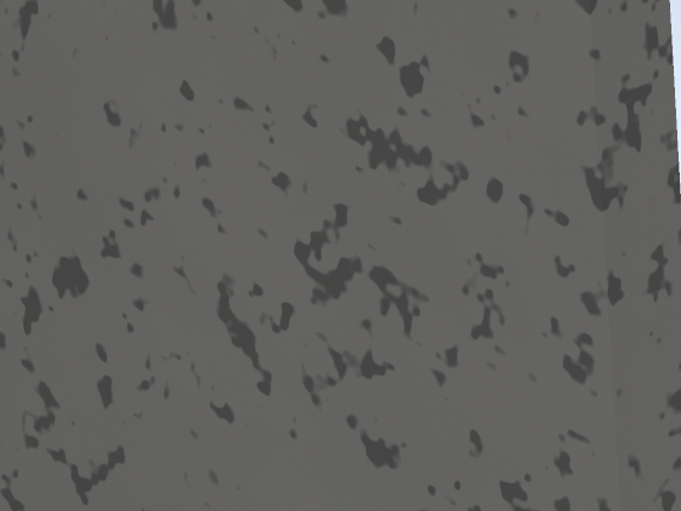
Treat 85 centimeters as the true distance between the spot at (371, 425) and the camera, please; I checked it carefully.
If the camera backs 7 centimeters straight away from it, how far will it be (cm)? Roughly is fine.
Going by the figure you gave, it's 92 centimeters.
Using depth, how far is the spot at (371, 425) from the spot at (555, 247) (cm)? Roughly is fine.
6 centimeters
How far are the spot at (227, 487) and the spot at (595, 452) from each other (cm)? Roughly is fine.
It comes to 9 centimeters.
